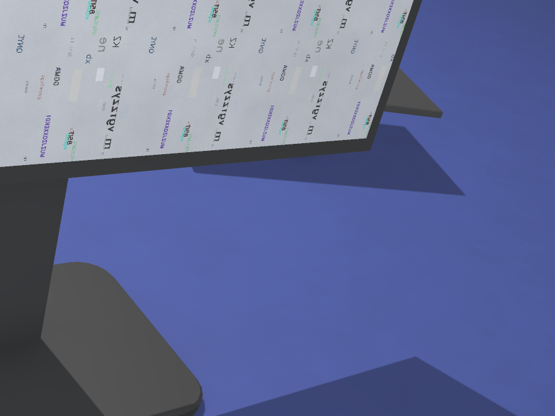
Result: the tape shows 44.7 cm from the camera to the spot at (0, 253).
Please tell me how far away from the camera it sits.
44.7 cm from the camera.
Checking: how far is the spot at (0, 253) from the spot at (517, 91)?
Straight line: 82.2 cm.
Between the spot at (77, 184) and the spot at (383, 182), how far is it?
I get 27.2 cm.
